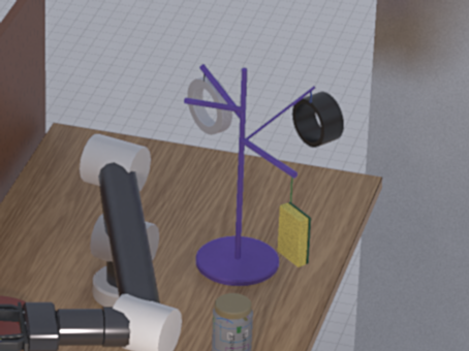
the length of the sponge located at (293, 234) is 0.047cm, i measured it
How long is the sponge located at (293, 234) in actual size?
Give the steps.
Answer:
0.047cm can't be right, so I'll go by the picture.
Distance from the camera ≈ 517.1 cm
Edge pixels: (292, 262), (295, 205)
Size in pixels = √((295 - 292)² + (262 - 205)²) = 57 px
Focal length ≈ 2860 px
Real size = distance from the camera × size in pixels / focal length = 517.1 × 57 / 2860 = 10.3 cm
